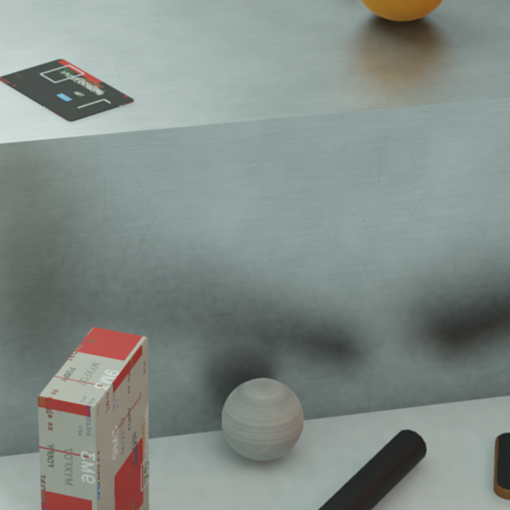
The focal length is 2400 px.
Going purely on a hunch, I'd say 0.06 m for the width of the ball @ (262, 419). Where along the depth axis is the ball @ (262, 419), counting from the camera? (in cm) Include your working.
Physical size ≈ 5.5 cm
Edges: (222, 419), (303, 419)
Size in pixels = 303 - 222 = 81 px
Distance = focal length · physical size / size in pixels = 2400 · 5.5 / 81 = 163.0 cm
